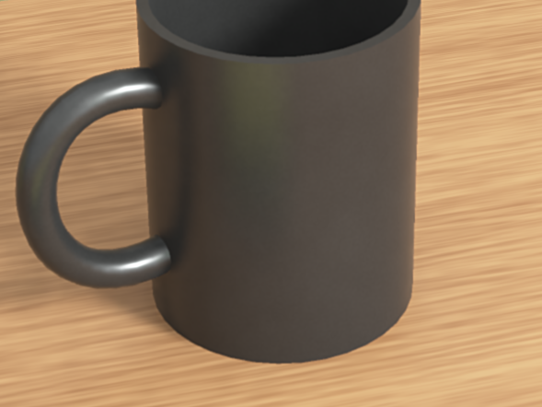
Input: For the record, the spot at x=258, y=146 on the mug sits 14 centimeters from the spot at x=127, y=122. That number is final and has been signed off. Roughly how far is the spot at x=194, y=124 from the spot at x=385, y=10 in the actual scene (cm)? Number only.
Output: 6.5
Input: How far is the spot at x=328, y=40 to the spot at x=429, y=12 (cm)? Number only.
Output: 13.9
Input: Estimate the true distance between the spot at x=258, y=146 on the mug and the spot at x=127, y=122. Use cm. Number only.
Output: 14
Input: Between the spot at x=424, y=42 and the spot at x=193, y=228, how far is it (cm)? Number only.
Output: 17.5
